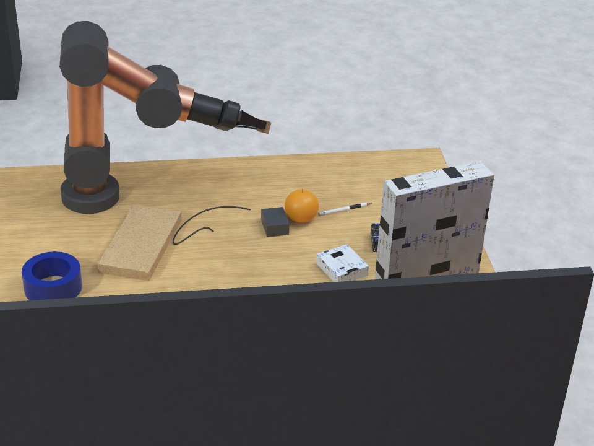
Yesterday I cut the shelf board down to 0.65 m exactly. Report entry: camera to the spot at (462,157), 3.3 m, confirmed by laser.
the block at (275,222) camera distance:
2.04 m.
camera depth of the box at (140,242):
1.99 m.
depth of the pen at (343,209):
2.12 m.
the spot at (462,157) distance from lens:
3.3 m.
